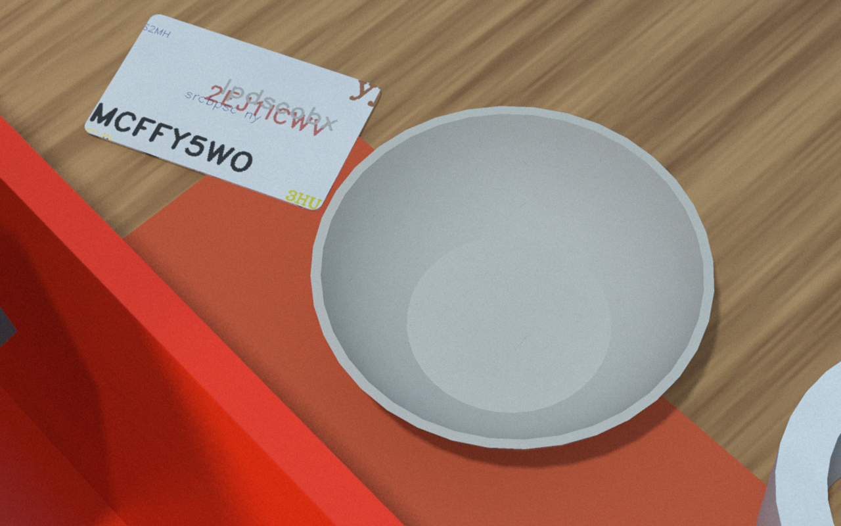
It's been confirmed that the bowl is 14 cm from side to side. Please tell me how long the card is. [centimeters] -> around 10 cm
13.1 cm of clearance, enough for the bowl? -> no
